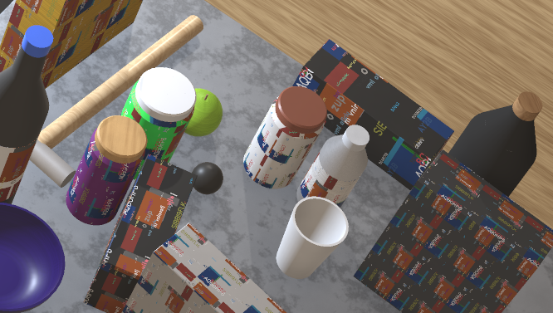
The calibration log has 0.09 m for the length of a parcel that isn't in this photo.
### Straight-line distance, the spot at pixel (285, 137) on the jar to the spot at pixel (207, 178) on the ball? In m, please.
0.11 m

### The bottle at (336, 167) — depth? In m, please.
2.36 m

